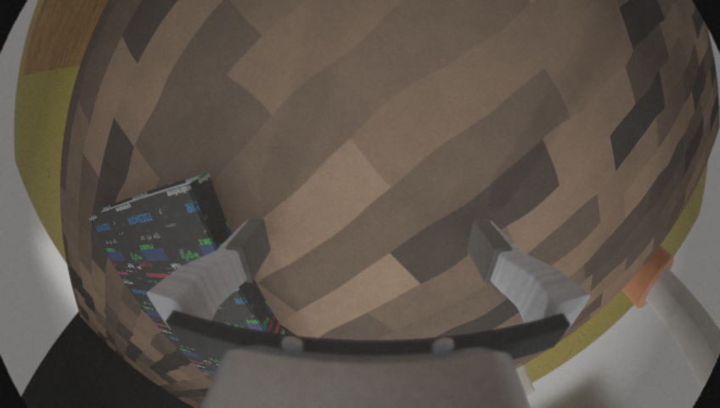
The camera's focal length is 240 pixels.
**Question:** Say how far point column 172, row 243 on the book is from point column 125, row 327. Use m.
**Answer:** ~0.31 m

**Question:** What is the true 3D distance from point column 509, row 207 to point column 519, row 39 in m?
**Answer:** ~0.08 m

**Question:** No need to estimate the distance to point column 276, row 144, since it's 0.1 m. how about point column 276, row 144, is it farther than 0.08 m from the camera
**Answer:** yep

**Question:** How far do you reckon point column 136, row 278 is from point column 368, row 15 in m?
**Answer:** ~0.22 m

